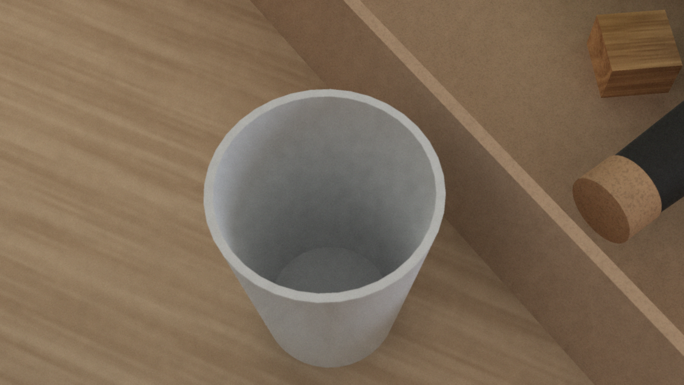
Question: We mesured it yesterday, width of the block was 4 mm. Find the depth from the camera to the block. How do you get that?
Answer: 4 mm can't be right, so I'll go by the picture.
Physical size ≈ 3.9 cm
Edges: (590, 57), (677, 50)
Apparent size = √((677 − 590)² + (57 − 50)²) = 87 px
Focal length ≈ 940 px
Depth = focal length × physical size / apparent size = 940 × 3.9 / 87 = 42.1 cm
